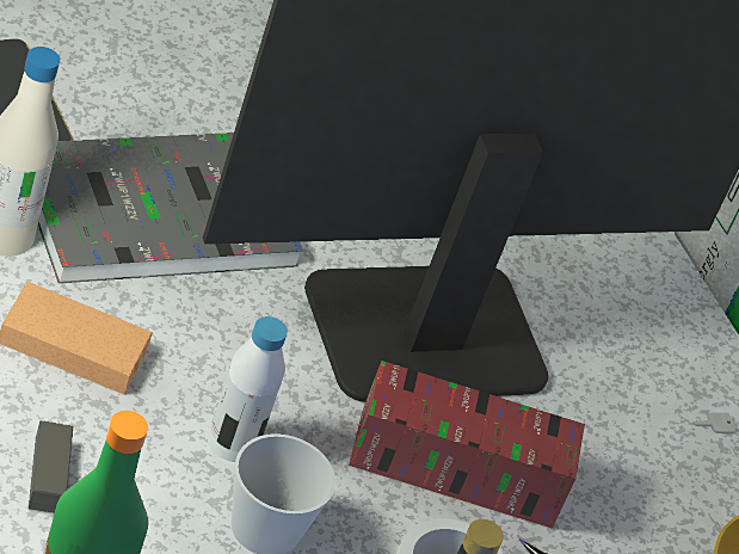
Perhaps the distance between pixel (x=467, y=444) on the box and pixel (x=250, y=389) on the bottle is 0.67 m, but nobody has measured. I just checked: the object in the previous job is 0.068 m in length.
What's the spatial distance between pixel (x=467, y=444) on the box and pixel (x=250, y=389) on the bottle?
0.21 m.
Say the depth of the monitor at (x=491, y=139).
2.55 m.
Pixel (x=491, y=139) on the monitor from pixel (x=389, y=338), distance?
0.27 m.
